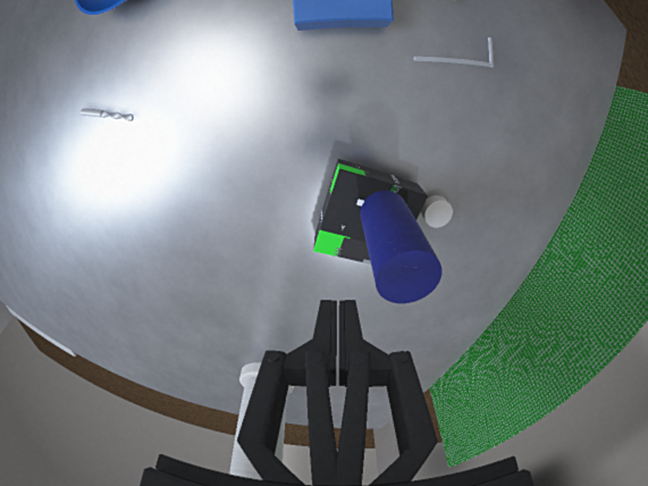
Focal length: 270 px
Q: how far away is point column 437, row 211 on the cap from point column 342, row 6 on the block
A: 186 mm
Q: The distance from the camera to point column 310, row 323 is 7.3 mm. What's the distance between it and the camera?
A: 7.3 mm can't be right. It looks like about 324 mm.
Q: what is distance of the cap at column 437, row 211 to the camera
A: 226 mm
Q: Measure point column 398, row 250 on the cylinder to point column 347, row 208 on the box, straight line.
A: 83 mm
